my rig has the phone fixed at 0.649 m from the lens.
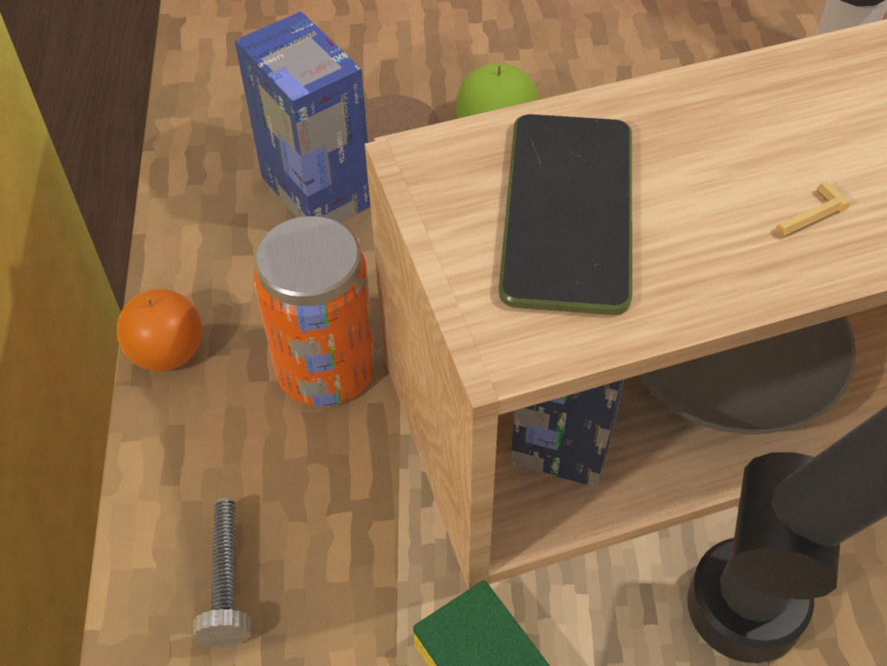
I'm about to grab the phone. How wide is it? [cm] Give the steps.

Distance from the camera ≈ 64.9 cm (given)
Endpoints: (506, 210), (631, 218)
Size in the image = √((631 − 506)² + (218 − 210)²) = 125 px
Focal length ≈ 1080 px
True size = distance from the camera × size in the image / focal length = 64.9 × 125 / 1080 = 7.5 cm
